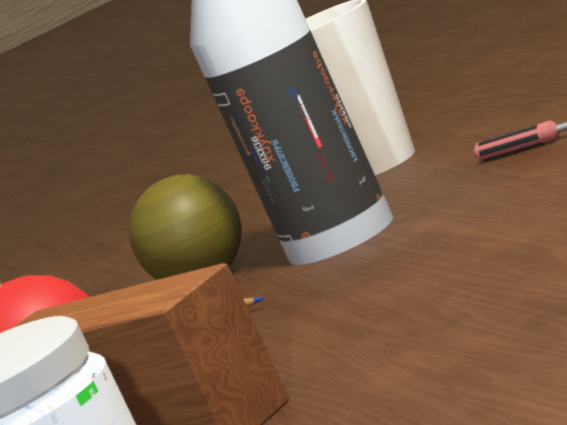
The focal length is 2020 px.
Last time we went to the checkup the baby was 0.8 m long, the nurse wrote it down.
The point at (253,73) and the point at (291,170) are 0.058 m apart.
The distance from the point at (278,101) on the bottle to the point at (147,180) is 0.534 m.
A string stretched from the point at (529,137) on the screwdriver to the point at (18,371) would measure 0.488 m.
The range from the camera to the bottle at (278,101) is 1.108 m.
